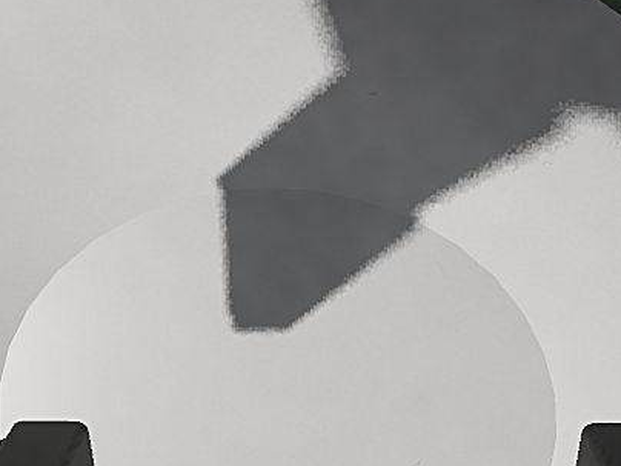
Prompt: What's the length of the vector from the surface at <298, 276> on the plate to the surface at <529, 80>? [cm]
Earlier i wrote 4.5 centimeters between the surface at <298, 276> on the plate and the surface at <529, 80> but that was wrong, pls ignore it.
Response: 4.7

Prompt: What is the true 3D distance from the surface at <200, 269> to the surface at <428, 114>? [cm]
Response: 4.4

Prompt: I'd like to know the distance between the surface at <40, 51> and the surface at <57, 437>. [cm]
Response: 4.8

